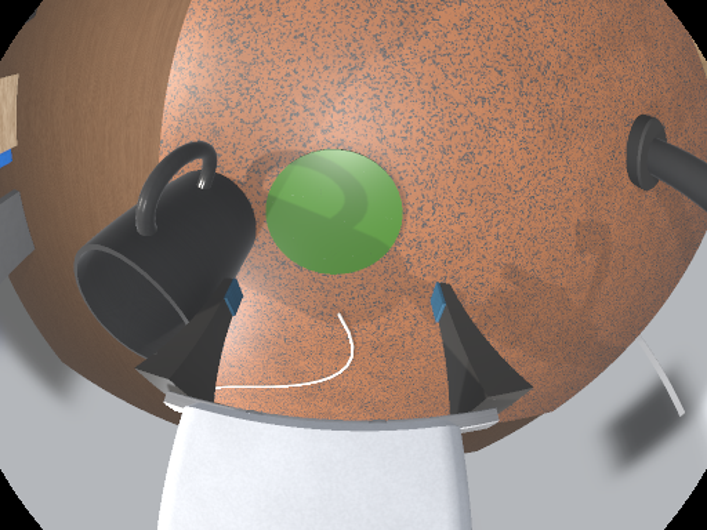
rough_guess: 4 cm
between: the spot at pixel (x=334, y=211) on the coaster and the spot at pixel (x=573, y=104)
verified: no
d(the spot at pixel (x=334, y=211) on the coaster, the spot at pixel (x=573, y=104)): 23 cm.
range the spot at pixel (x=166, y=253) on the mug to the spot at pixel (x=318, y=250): 12 cm.
